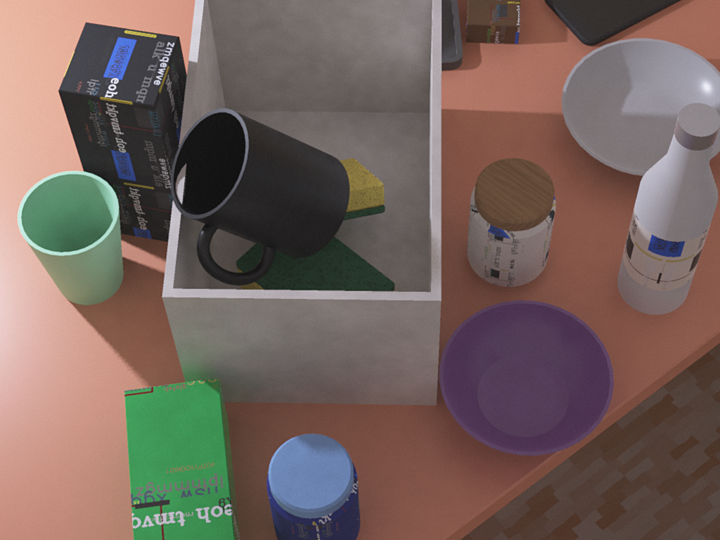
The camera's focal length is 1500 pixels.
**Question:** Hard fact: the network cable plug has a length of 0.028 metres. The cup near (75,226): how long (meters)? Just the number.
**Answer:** 0.114

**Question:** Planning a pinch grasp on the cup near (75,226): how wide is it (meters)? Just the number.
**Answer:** 0.074

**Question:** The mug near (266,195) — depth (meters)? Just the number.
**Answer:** 1.092

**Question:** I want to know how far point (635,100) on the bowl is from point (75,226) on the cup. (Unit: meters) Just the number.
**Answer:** 0.514

